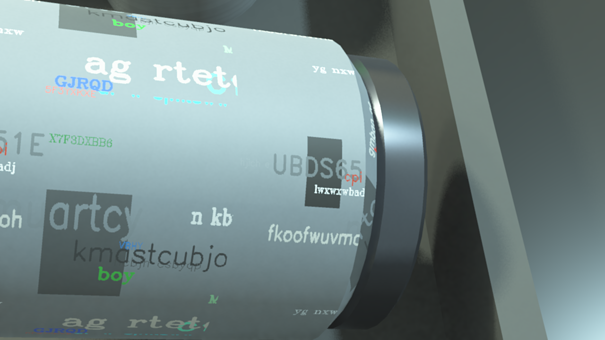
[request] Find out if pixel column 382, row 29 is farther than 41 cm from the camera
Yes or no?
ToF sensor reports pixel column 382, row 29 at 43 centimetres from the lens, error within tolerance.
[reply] yes
